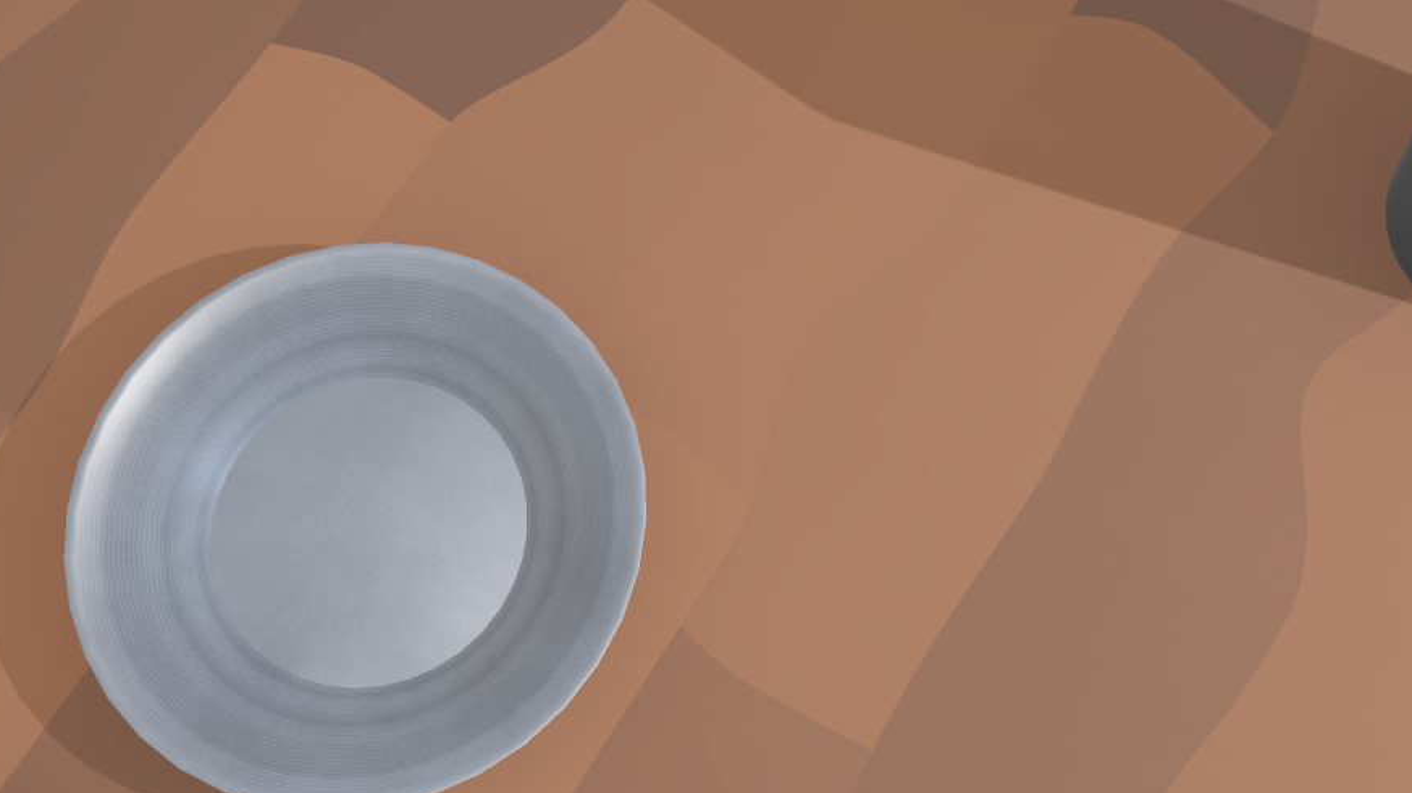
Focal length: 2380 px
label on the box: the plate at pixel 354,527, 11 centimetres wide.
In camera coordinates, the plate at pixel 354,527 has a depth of 46.3 centimetres.
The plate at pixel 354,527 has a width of 11 centimetres.
